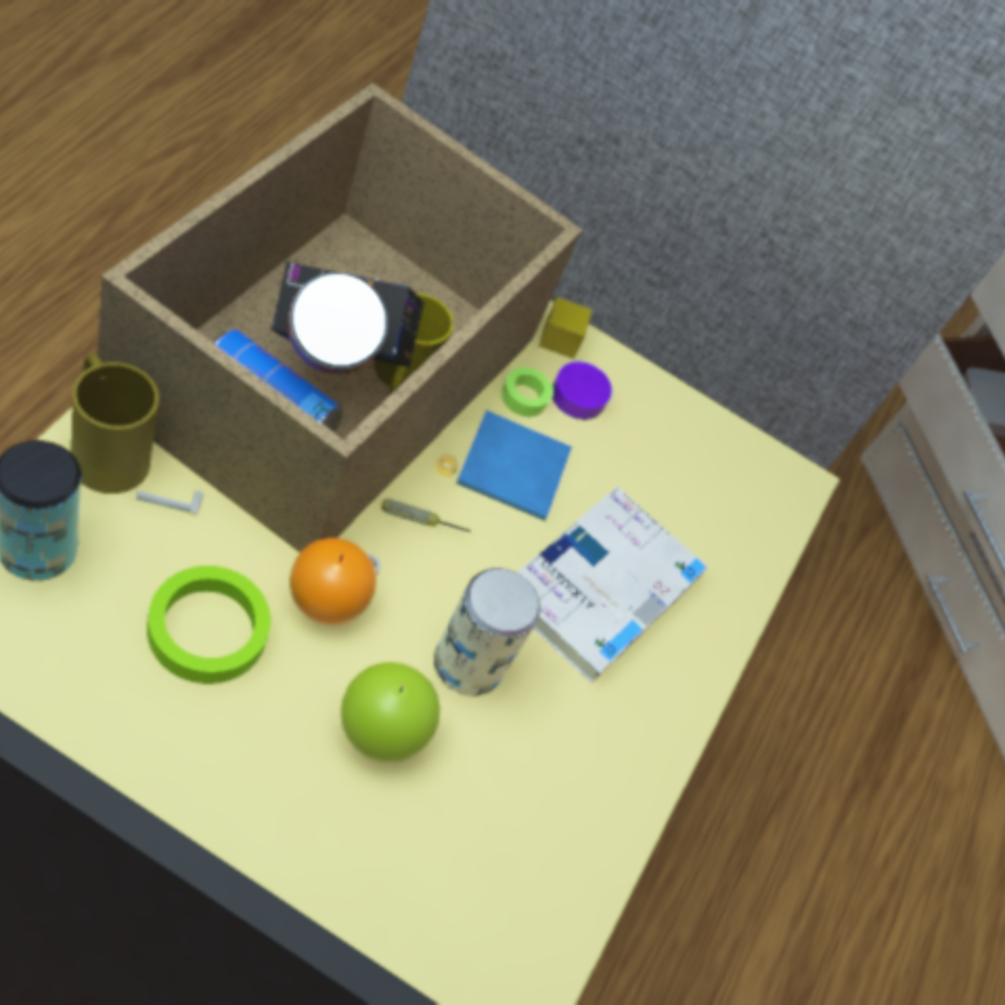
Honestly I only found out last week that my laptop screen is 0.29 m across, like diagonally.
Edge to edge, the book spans 0.12 m.
